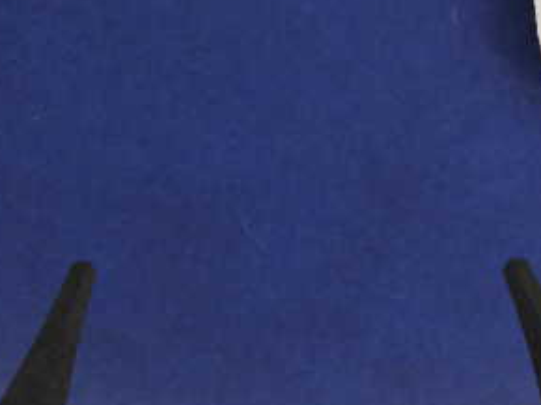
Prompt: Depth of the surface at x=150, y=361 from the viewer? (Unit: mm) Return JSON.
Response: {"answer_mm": 300}

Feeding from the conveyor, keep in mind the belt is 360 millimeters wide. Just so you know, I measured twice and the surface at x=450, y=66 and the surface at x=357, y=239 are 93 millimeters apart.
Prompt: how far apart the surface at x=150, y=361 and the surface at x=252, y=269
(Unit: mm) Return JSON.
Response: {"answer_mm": 147}

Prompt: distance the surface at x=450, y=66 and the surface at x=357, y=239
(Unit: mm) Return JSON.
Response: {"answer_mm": 93}

